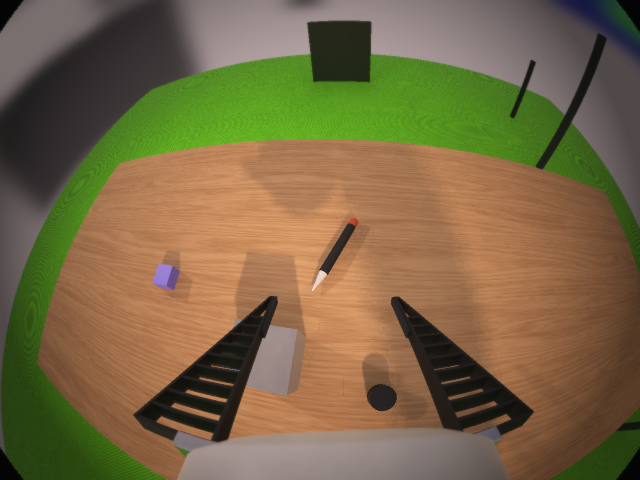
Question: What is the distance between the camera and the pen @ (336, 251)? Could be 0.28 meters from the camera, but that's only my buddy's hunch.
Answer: 0.253 meters

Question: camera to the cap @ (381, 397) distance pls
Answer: 0.166 meters

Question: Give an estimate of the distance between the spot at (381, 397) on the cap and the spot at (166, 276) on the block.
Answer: 0.267 meters

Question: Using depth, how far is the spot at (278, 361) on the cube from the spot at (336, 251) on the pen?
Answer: 0.131 meters

